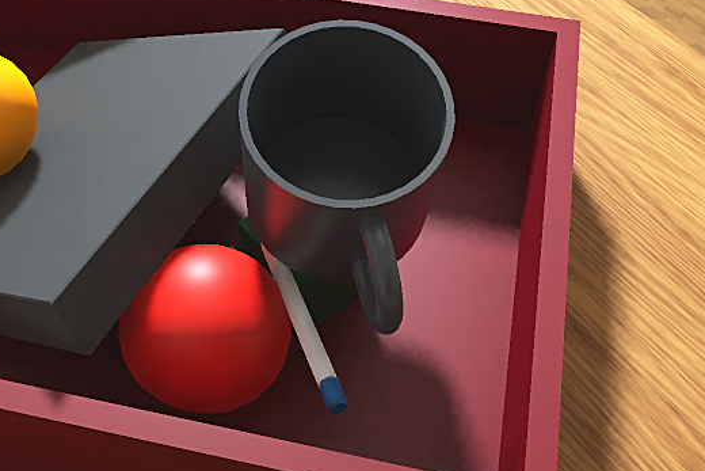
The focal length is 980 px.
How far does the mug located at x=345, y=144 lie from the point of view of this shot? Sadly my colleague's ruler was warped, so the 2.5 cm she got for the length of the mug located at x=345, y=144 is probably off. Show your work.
Physical size ≈ 10.9 cm
Edge pixels: (303, 274), (371, 24)
Size in pixels = √((371 − 303)² + (274 − 24)²) = 259 px
Depth = focal length × physical size ÷ size in pixels = 980 × 10.9 ÷ 259 = 41.2 cm
